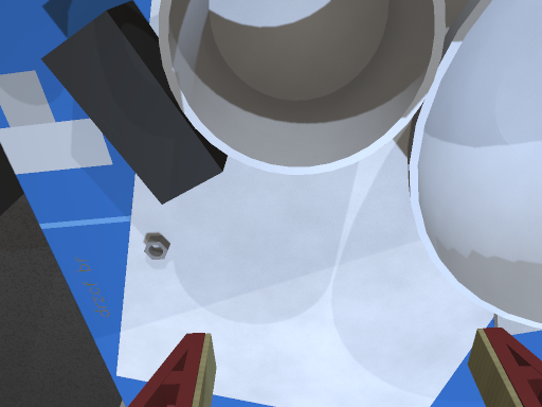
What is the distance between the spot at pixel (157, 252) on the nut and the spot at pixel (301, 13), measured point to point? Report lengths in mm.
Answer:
around 158 millimetres
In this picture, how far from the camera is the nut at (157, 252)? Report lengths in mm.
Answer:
around 267 millimetres
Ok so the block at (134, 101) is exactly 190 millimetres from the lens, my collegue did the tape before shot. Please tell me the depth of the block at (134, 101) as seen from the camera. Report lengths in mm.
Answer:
190 millimetres
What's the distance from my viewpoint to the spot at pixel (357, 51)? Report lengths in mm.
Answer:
around 203 millimetres
